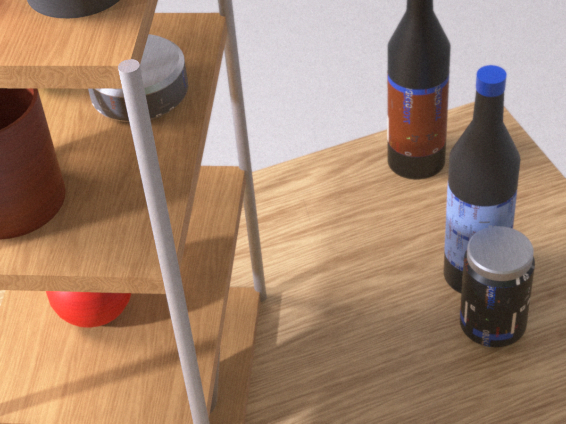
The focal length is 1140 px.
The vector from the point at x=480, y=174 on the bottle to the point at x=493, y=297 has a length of 13.2 cm.
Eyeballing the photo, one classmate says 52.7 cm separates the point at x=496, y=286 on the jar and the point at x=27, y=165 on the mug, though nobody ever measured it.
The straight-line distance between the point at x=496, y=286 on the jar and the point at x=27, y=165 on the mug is 56.3 cm.
